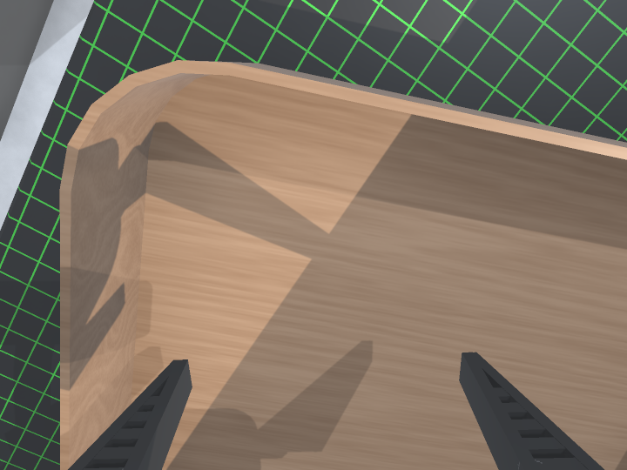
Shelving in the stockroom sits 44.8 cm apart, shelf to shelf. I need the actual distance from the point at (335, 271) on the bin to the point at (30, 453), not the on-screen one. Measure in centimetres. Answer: 18.3
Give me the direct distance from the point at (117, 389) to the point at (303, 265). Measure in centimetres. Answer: 9.2
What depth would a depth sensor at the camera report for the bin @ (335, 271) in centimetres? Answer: 18.4
